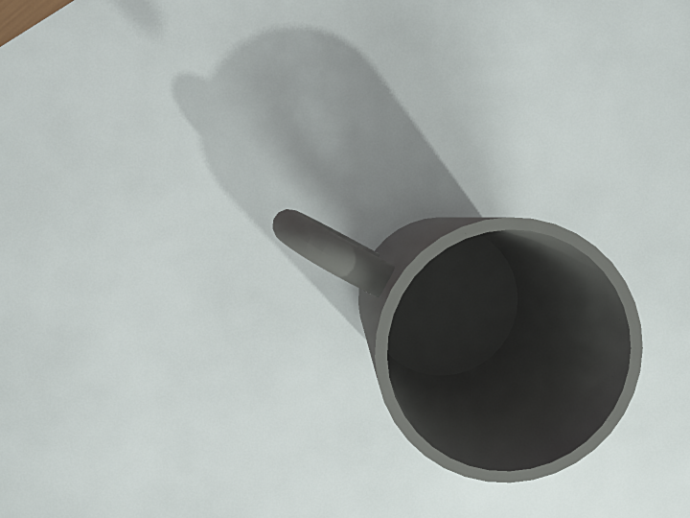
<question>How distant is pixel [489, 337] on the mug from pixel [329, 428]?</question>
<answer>75 mm</answer>
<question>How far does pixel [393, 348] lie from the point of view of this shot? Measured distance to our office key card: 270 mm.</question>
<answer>219 mm</answer>
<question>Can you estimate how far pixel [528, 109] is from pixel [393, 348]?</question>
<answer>109 mm</answer>
